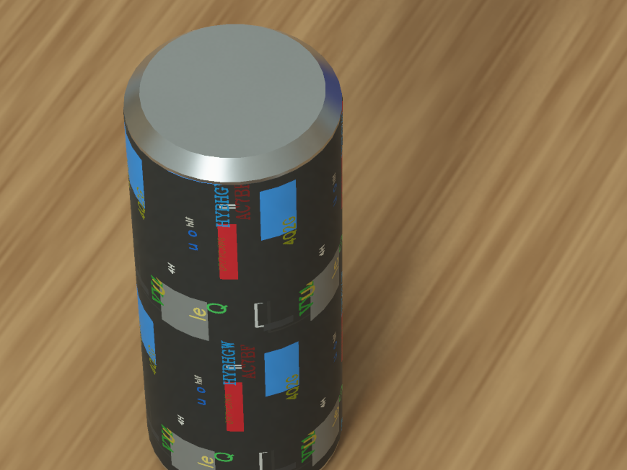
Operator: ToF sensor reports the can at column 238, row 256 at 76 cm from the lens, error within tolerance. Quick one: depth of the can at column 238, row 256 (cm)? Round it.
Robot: 76 cm
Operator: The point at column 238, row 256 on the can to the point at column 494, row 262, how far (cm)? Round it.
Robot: Approx. 15 cm
